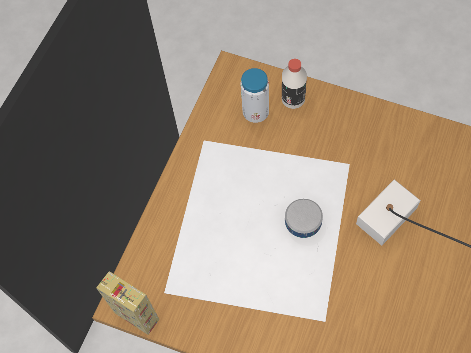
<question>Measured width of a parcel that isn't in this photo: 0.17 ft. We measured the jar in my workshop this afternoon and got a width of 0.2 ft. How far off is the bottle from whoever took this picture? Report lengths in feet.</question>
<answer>5.3 ft.</answer>
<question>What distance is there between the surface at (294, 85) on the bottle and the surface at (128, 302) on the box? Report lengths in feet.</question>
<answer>2 ft.</answer>
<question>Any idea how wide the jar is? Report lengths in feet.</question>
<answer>0.2 ft.</answer>
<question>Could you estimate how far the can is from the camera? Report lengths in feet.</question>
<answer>5.1 ft.</answer>
